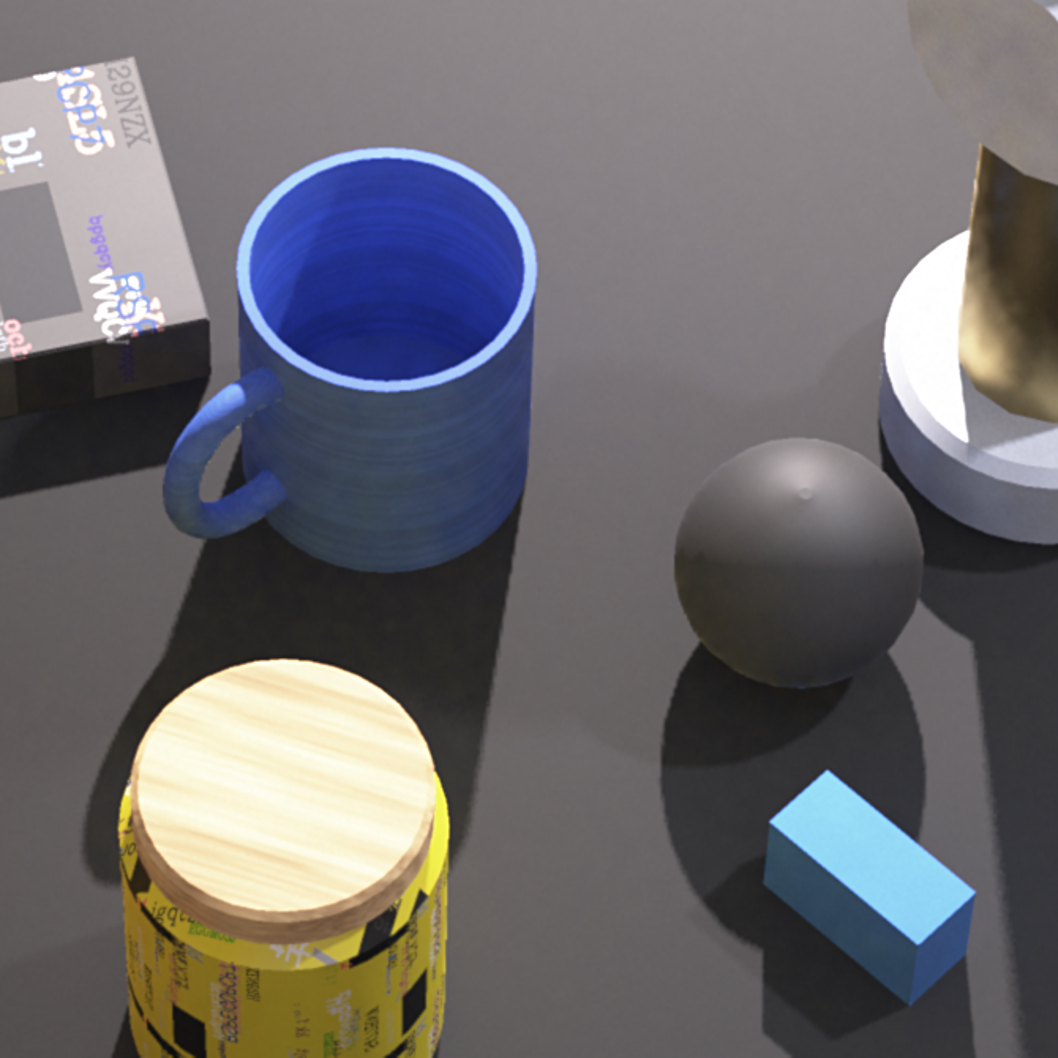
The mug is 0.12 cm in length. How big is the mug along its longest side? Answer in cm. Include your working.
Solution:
0.12 cm can't be right, so I'll go by the picture.
Distance from the camera ≈ 176.8 cm
Edge pixels: (328, 560), (409, 150)
Size in the image = √((409 − 328)² + (560 − 150)²) = 418 px
Focal length ≈ 6530 px
True size = distance from the camera × size in the image / focal length = 176.8 × 418 / 6530 = 11.3 cm
